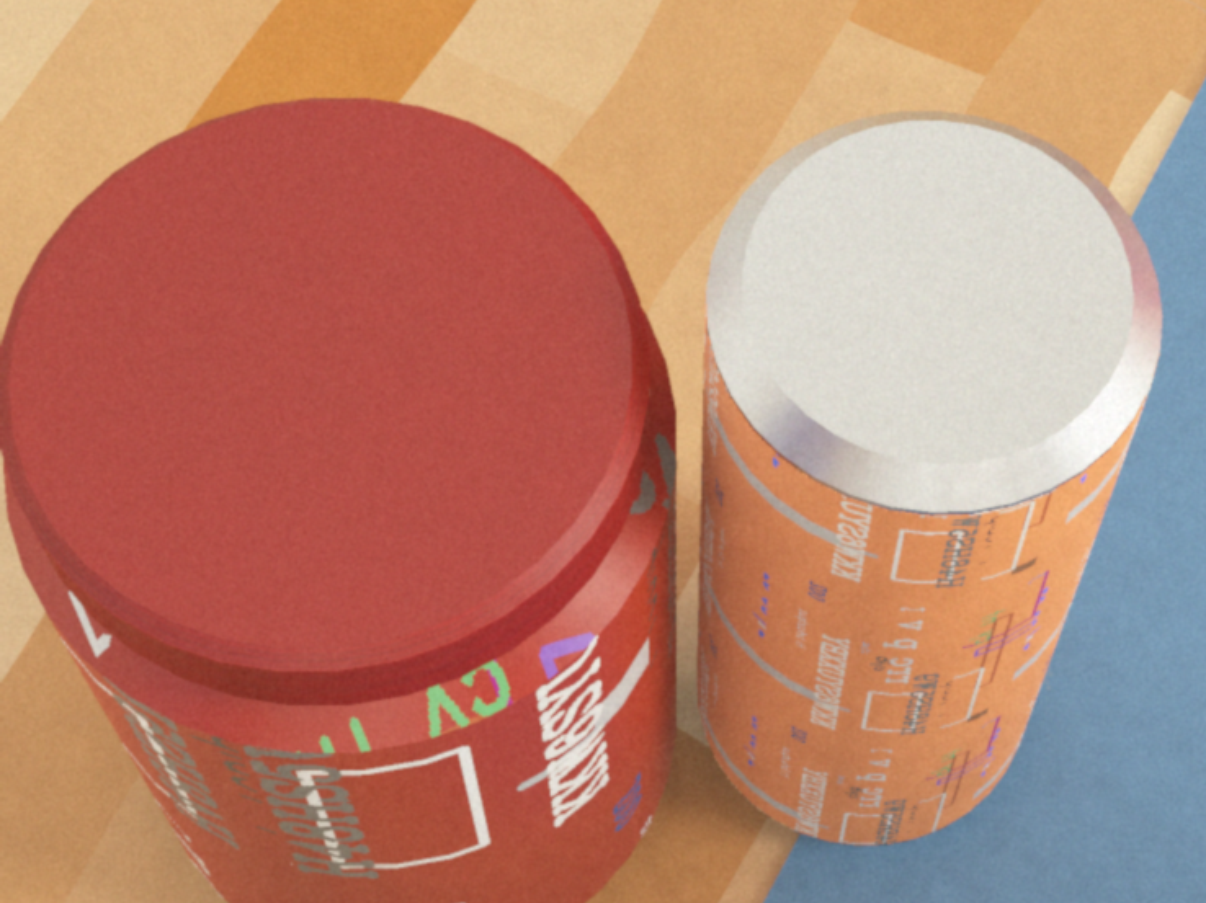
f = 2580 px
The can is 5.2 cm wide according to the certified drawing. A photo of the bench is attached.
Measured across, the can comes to 5.2 cm.
